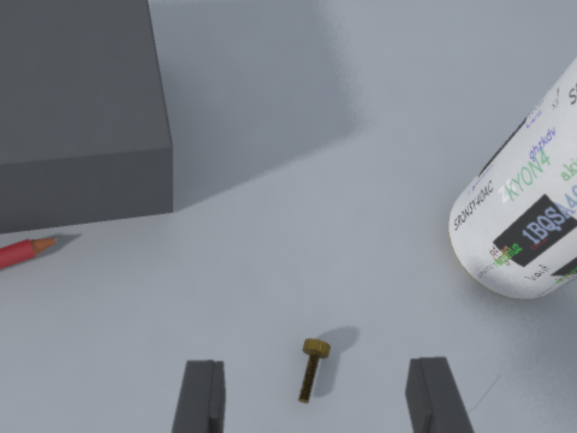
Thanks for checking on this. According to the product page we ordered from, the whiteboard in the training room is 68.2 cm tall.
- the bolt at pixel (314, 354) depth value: 22.5 cm
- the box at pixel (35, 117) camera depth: 20.1 cm
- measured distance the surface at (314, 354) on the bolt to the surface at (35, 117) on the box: 12.1 cm
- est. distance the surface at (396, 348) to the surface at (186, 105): 13.1 cm
